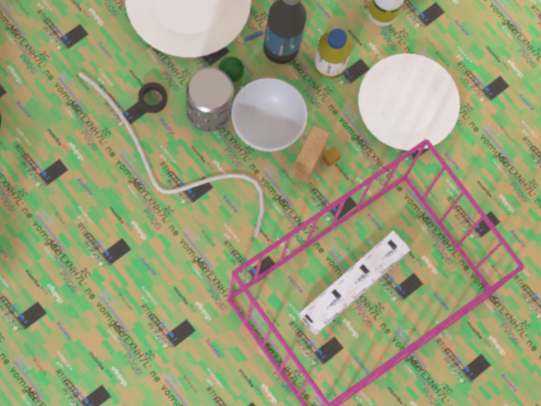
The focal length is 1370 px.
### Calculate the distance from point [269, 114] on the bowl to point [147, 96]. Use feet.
0.7 feet

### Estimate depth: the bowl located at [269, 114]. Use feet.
7.4 feet

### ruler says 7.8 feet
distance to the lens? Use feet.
7.8 feet

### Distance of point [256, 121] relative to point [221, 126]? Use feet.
0.2 feet

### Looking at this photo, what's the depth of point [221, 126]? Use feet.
7.7 feet

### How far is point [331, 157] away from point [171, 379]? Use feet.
1.5 feet

